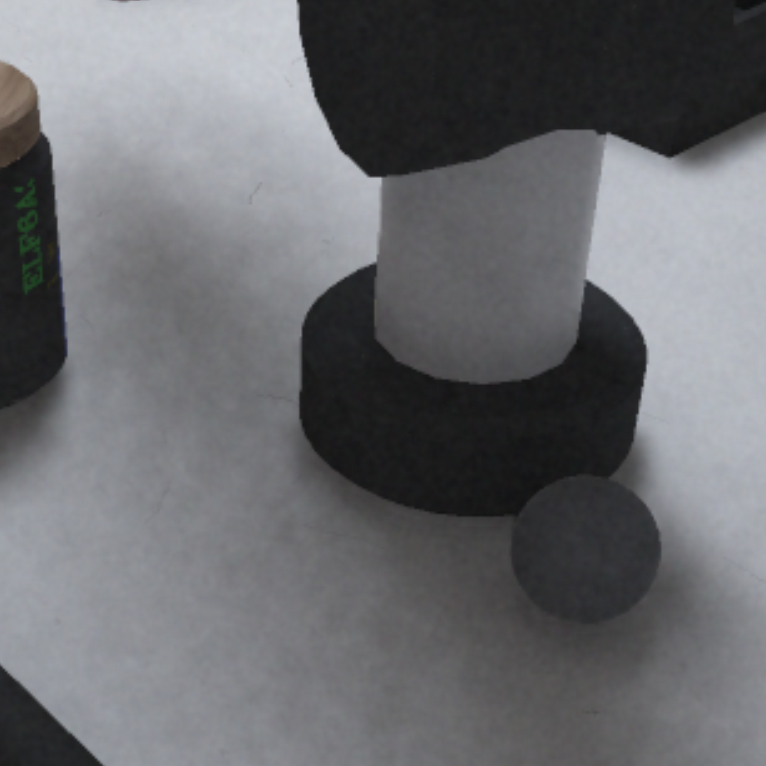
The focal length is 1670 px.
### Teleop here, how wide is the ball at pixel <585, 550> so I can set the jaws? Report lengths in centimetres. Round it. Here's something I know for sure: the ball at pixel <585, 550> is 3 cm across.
3 cm.

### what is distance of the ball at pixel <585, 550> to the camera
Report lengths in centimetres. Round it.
Approximately 33 cm.

